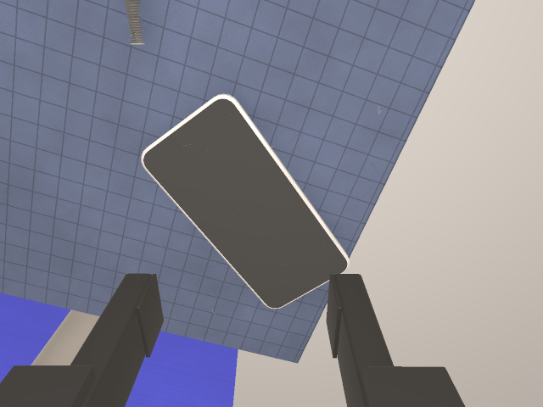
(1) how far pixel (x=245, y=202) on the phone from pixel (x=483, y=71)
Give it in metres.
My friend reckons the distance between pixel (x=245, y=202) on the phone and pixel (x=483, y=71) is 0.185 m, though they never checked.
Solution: 1.172 m
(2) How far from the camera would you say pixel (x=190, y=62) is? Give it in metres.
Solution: 0.215 m
